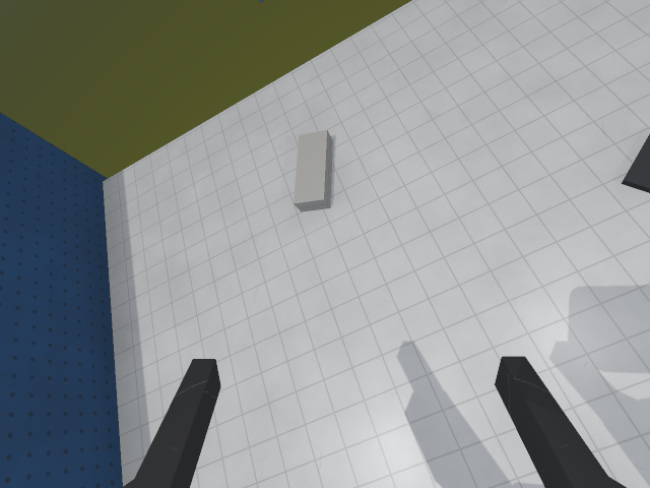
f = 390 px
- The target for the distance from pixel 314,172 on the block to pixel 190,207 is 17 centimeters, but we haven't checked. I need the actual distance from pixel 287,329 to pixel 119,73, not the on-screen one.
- 249.4 centimeters
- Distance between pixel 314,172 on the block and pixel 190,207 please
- 16.2 centimeters
